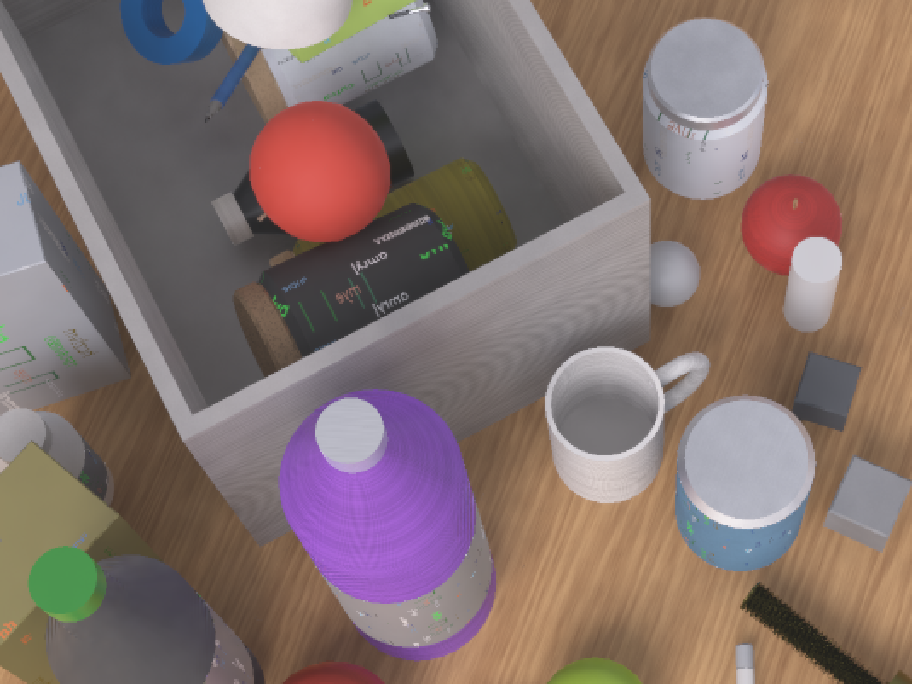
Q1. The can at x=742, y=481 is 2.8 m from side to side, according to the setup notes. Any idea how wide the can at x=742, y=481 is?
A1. About 2.8 in, going by the photo. Is 2.8 m a typo?

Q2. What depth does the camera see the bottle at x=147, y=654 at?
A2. 39.3 in

